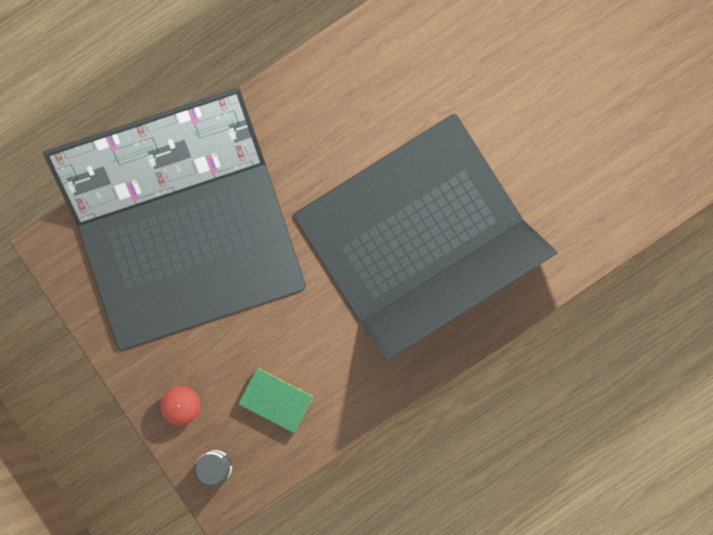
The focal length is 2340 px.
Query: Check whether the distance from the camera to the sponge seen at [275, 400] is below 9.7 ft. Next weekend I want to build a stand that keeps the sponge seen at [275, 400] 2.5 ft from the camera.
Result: nope
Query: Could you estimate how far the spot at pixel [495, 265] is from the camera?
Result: ~13.5 ft
